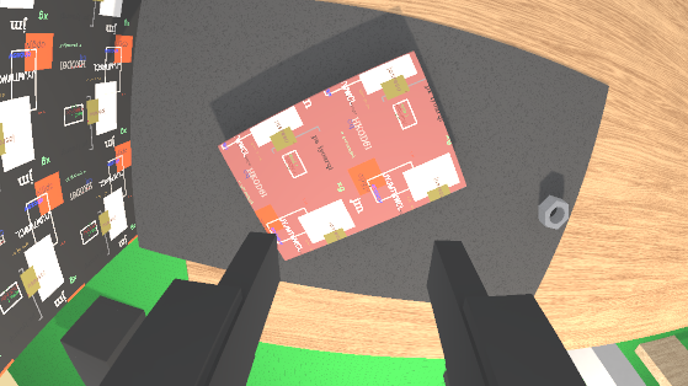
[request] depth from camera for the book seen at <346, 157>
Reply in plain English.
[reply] It's 35.4 centimetres away.
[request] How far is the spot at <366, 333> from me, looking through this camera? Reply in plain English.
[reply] I'd say 48.1 centimetres.
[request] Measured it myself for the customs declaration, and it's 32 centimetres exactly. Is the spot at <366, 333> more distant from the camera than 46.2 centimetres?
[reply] No.
